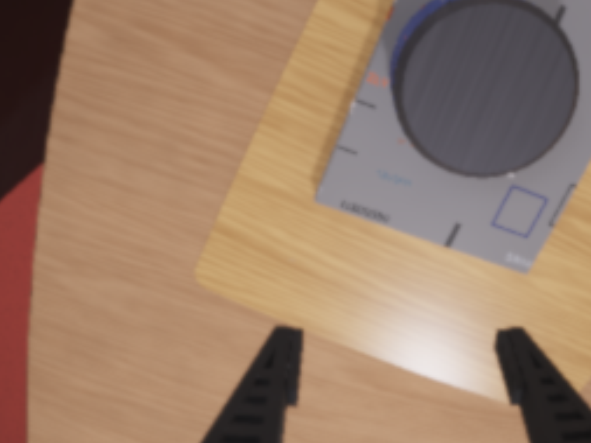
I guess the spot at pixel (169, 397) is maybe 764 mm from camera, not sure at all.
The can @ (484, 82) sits 250 mm from the camera.
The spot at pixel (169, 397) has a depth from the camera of 412 mm.
